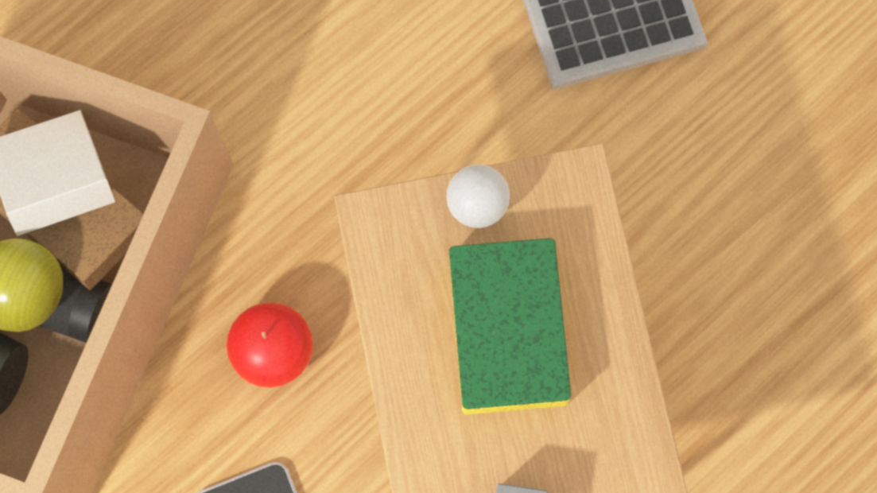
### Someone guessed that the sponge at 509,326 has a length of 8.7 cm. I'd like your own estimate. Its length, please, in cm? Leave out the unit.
11.3

